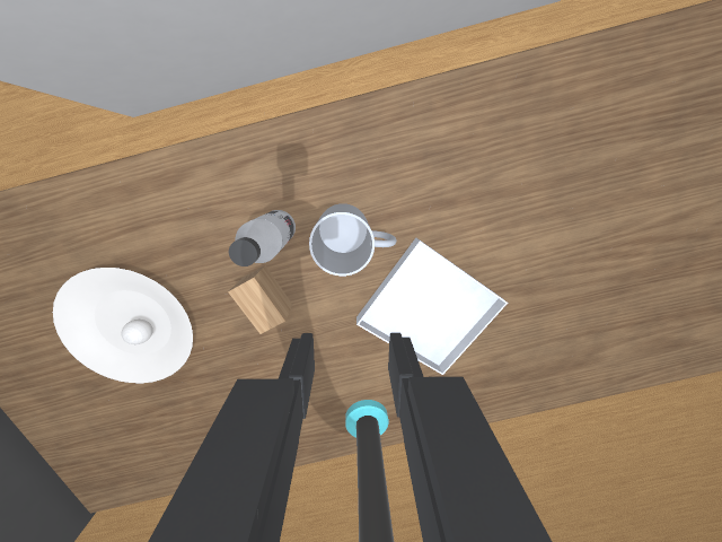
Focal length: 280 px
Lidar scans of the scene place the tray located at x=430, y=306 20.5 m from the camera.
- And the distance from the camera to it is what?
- I think there's been a mix-up: it looks like 20.5 inches, not 20.5 m.
